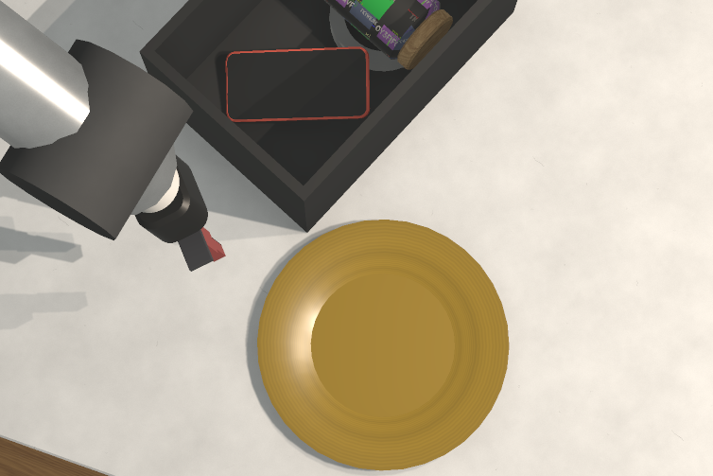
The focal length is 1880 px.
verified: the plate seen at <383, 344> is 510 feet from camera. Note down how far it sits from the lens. That 510 feet doesn't fit this picture. I'd estimate 5.9 feet.
